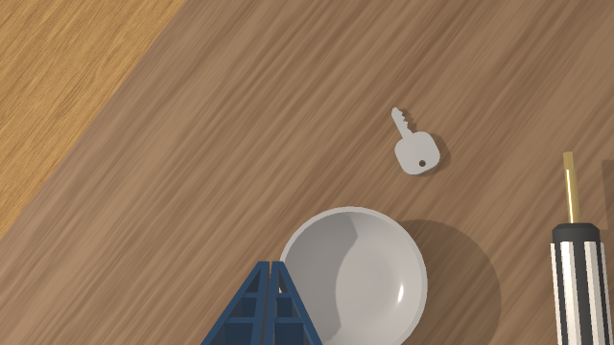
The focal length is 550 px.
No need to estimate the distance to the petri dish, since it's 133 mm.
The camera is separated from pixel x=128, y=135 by 377 mm.
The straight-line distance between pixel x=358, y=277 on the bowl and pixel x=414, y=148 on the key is 84 mm.
